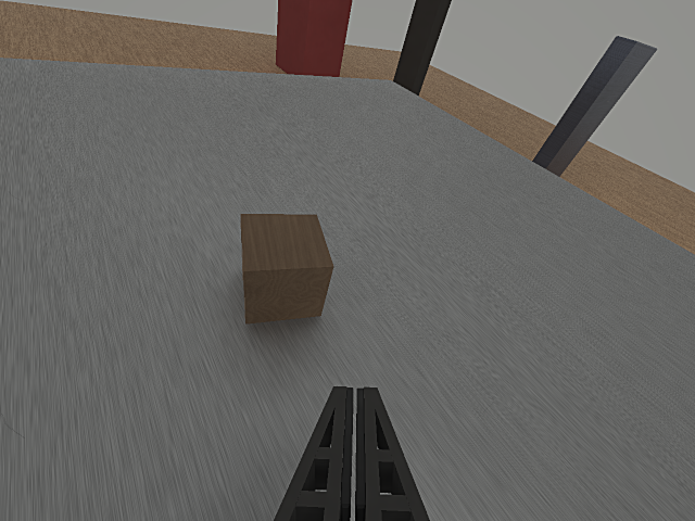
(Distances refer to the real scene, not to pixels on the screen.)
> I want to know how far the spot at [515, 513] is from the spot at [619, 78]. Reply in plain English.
Roughly 1.759m in a straight line.
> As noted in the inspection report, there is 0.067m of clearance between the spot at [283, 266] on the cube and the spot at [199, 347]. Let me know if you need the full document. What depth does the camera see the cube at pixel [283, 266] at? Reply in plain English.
0.162m from the camera.
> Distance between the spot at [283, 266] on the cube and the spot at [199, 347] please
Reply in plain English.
I get 0.067m.
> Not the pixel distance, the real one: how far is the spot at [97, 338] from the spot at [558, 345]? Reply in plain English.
0.298m
